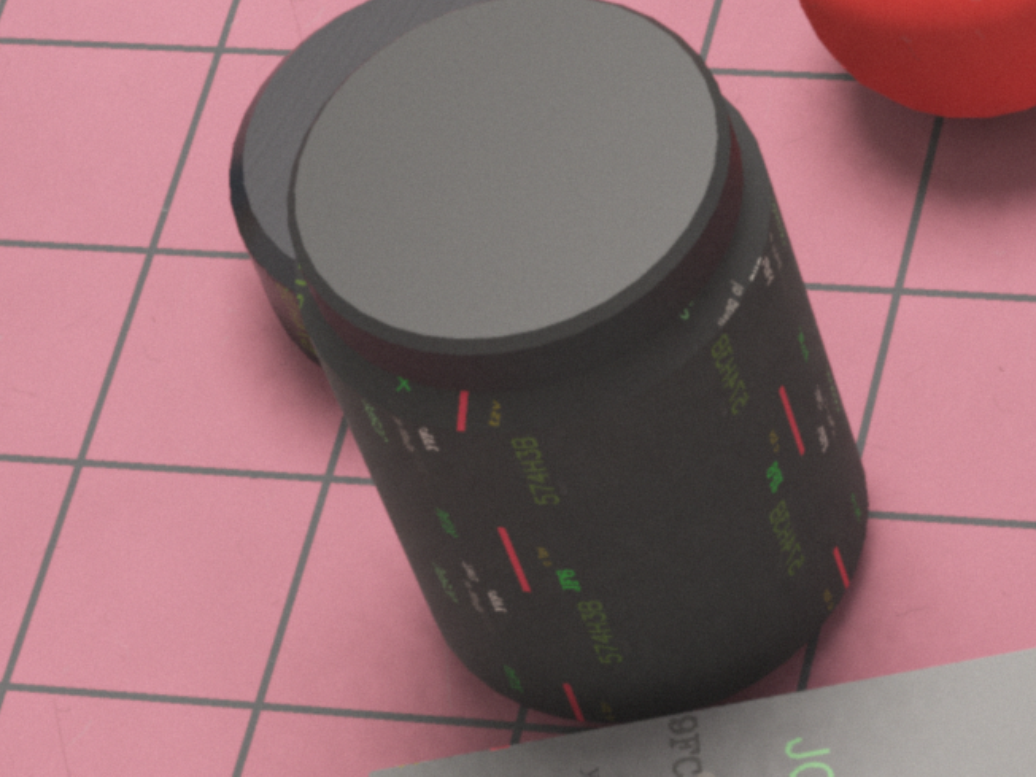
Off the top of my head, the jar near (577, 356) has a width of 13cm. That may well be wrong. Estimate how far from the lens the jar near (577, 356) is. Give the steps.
True size ≈ 8.3 cm
Edge pixels: (354, 433), (803, 284)
Apparent size = √((803 − 354)² + (433 − 284)²) = 473 px
Focal length ≈ 5660 px
Distance = focal length × true size ÷ apparent size = 5660 × 8.3 ÷ 473 = 99.3 cm
